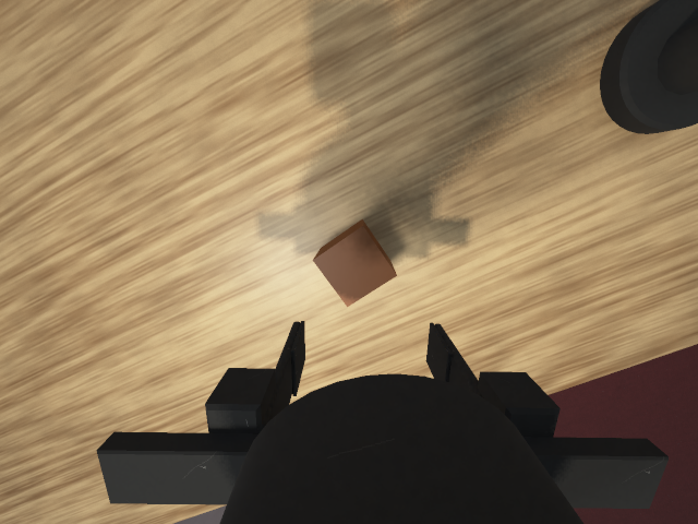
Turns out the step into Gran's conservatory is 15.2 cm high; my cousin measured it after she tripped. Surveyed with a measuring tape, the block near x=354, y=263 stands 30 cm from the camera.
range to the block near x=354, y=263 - 30 cm
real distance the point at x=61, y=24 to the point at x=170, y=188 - 19.7 cm
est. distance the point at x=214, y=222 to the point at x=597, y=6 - 47.8 cm
